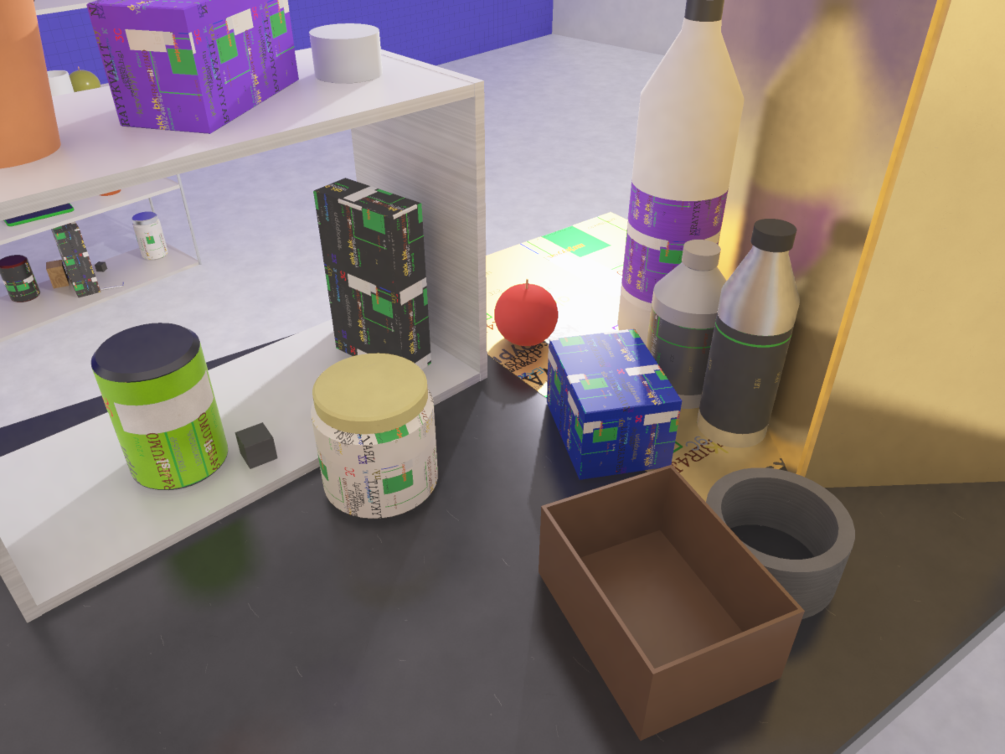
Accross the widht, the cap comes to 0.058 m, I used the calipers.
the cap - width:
0.058 m.
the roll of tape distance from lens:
0.67 m.
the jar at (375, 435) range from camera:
0.64 m.
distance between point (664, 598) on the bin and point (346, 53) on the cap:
0.523 m.
